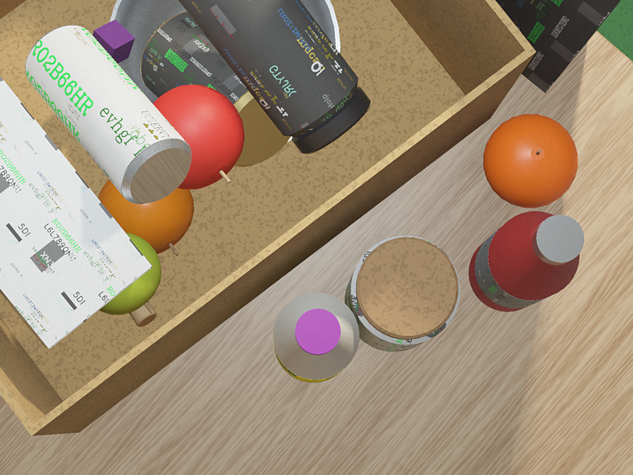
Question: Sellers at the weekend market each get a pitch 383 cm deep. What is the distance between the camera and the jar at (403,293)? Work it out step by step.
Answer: True size ≈ 7.7 cm
Edge pixels: (353, 313), (455, 269)
Apparent size = sqrt((455 - 353)^2 + (313 - 269)^2) = 111 px
Focal length ≈ 1530 px
Distance from the camera = focal length * true size / apparent size = 1530 * 7.7 / 111 = 106.1 cm
